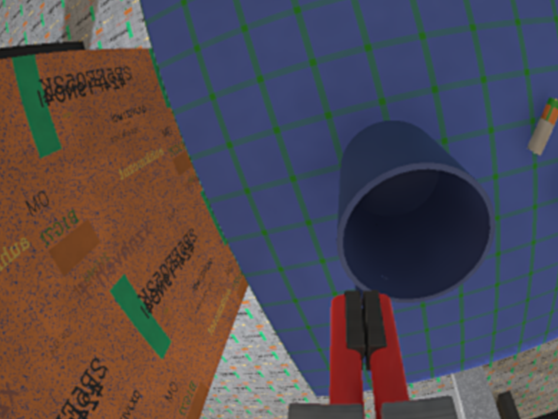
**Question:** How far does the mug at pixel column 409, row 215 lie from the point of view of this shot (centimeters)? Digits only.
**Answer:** 24.3

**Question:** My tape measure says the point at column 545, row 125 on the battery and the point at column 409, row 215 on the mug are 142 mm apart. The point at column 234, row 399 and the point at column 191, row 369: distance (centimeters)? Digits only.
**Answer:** 215.6

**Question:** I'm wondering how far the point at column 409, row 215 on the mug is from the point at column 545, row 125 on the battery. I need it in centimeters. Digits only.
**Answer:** 14.2

